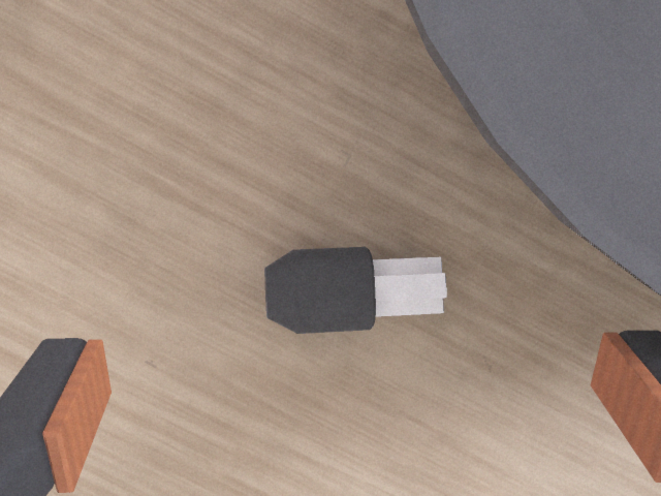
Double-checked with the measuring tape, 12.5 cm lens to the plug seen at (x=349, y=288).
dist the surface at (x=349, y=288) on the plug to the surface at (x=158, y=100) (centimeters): 5.8
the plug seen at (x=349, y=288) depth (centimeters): 12.5
